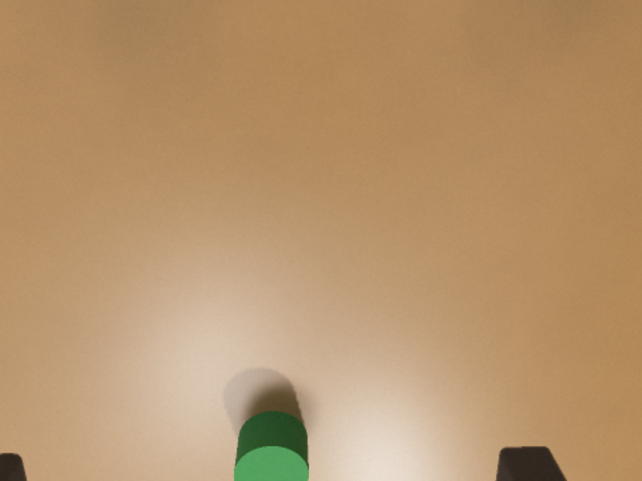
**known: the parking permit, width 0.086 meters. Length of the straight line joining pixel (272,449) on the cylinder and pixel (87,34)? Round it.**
Going straight from pixel (272,449) on the cylinder to pixel (87,34) covers 0.15 meters.

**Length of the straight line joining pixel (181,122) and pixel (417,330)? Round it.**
The Euclidean distance from pixel (181,122) to pixel (417,330) measures 0.12 meters.

